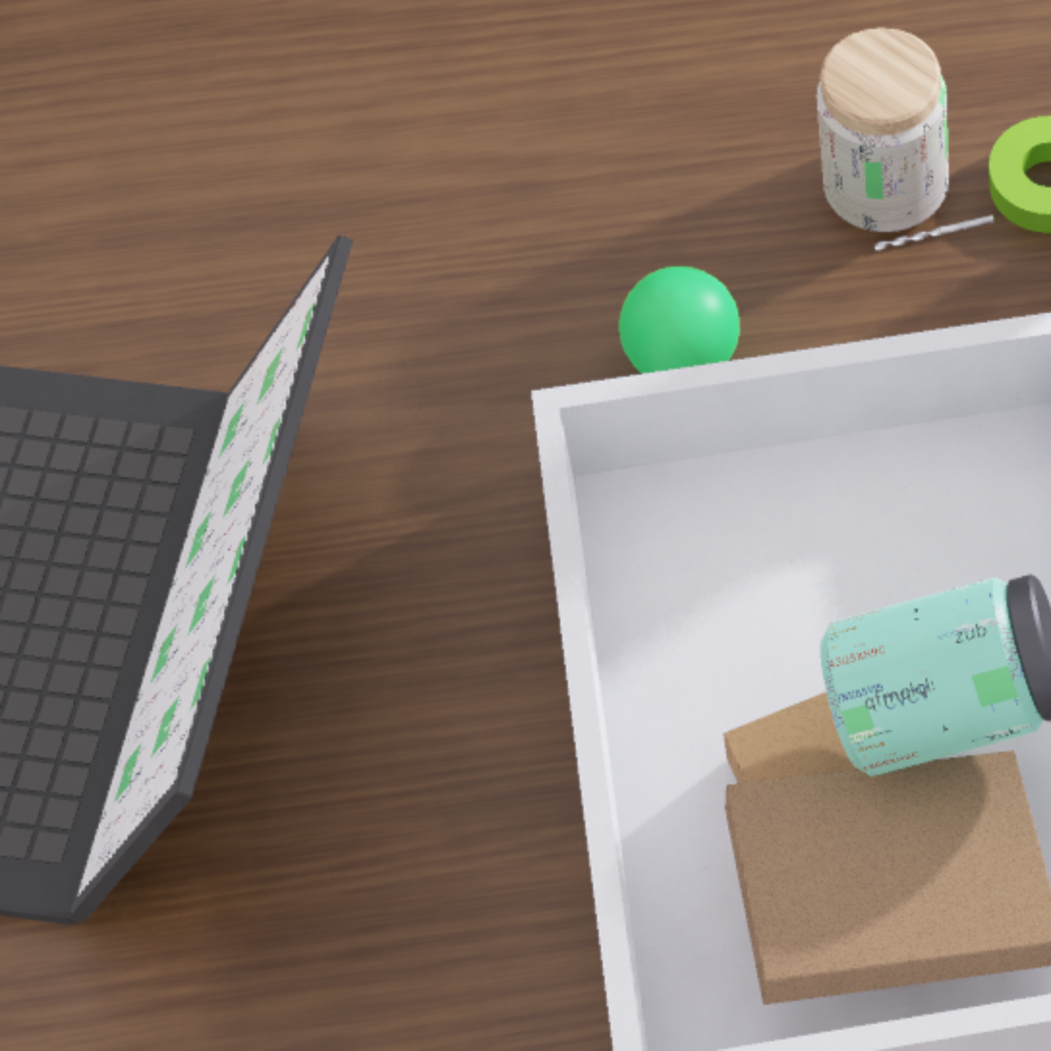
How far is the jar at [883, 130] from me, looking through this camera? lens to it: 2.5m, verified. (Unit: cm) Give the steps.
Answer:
Depth = 250.0 cm (given)
So the depth is 250.0 cm.
